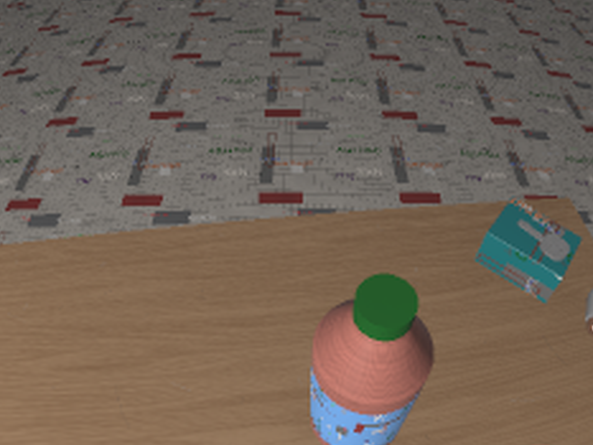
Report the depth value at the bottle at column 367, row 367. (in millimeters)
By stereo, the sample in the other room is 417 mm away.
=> about 235 mm
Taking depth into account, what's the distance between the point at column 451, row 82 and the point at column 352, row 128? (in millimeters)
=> about 497 mm
